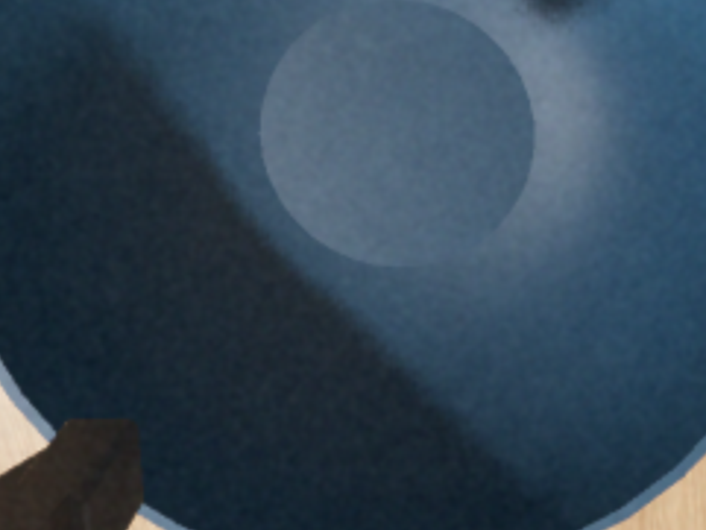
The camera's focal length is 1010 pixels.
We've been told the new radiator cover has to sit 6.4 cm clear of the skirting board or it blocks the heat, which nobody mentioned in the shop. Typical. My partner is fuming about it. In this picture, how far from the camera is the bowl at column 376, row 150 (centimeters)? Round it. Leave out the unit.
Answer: 25
